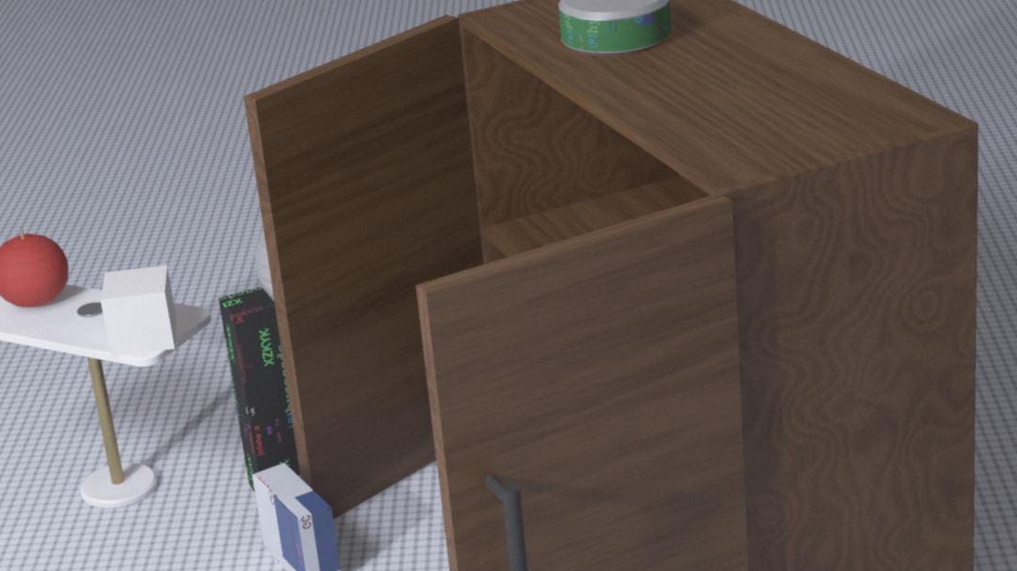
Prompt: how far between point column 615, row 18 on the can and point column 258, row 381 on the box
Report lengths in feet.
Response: 1.4

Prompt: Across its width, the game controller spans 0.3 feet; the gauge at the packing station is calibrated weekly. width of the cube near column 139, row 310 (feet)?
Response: 0.2

